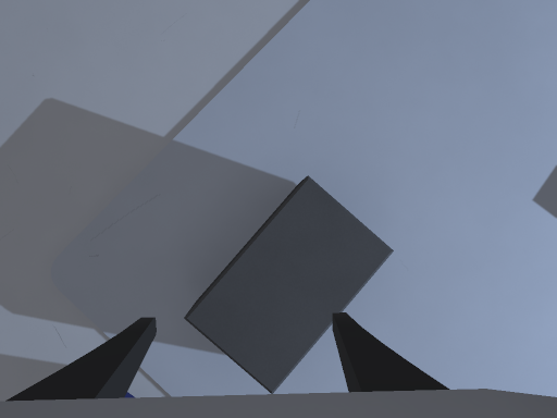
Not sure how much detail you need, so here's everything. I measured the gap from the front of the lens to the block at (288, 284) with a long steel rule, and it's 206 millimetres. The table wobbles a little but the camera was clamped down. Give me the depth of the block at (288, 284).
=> 206 millimetres
